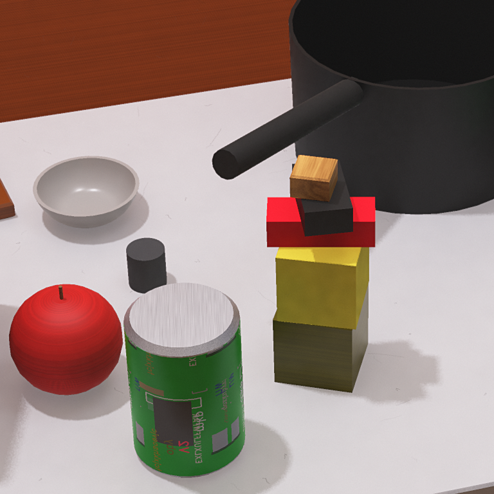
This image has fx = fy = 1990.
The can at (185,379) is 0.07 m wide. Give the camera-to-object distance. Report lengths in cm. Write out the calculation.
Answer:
Actual size ≈ 7.0 cm (as stated)
Opposite edges: (128, 382), (242, 377)
Apparent size = sqrt((242 - 128)^2 + (382 - 377)^2) = 114 px
Distance = focal length * actual size / apparent size = 1990 * 7.0 / 114 = 122.2 cm
